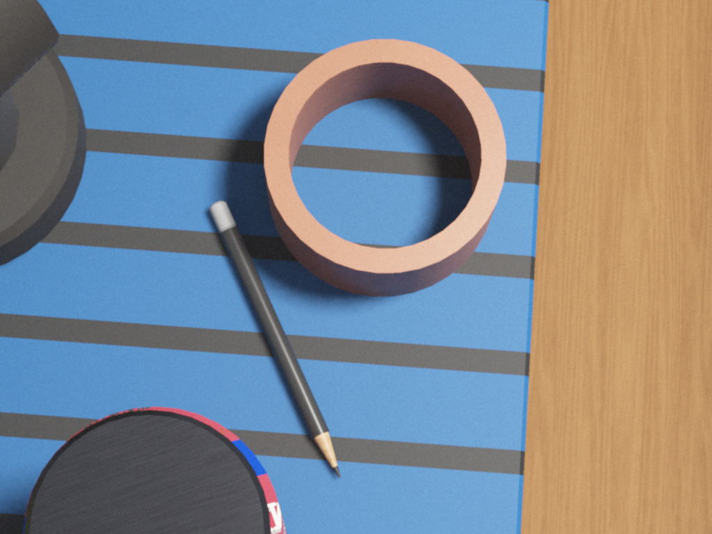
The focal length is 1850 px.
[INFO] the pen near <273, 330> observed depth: 75.2 cm
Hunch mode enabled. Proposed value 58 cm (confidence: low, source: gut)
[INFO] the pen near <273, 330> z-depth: 75.2 cm
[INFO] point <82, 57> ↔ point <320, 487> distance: 20.8 cm
